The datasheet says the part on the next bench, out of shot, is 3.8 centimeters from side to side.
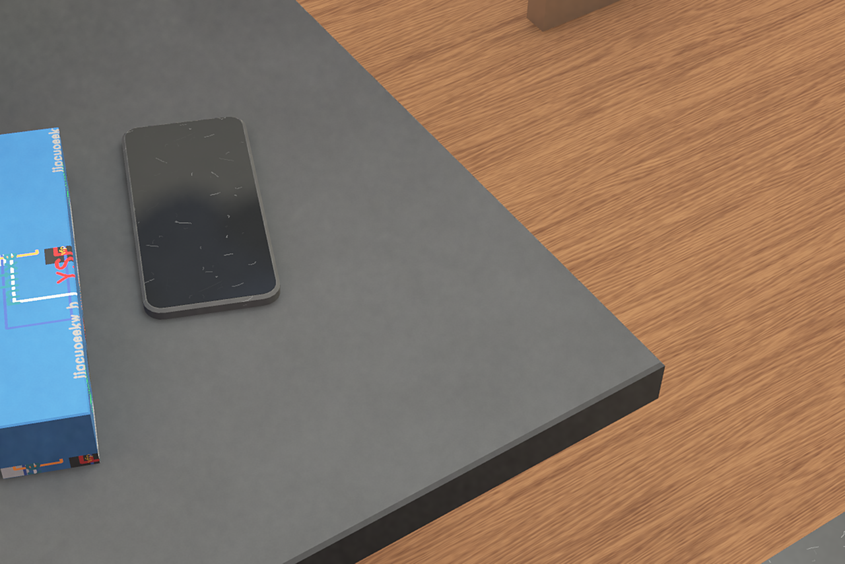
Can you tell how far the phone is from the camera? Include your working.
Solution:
Physical size ≈ 7.1 cm
Edges: (132, 225), (263, 208)
Size in the image = √((263 − 132)² + (225 − 208)²) = 132 px
Focal length ≈ 1560 px
Distance = focal length × physical size ÷ size in the image = 1560 × 7.1 ÷ 132 = 83.9 cm
